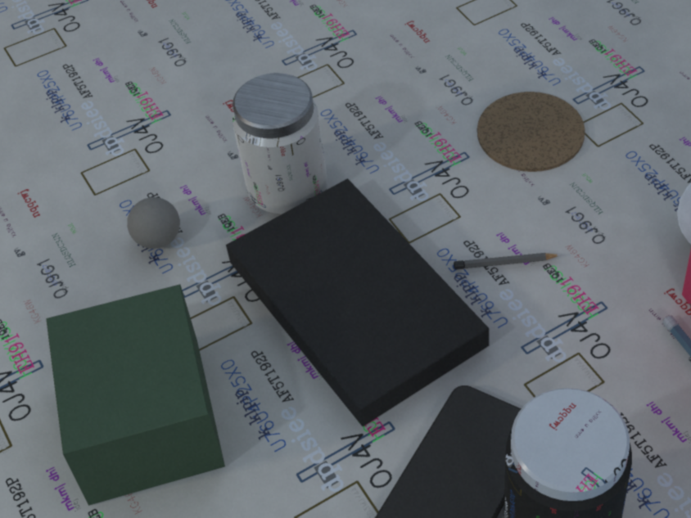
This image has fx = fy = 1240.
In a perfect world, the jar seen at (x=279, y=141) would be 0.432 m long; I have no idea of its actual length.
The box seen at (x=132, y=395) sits 0.856 m from the camera.
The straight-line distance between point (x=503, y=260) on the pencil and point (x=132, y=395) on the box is 0.318 m.
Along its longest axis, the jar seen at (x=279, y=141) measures 0.114 m.
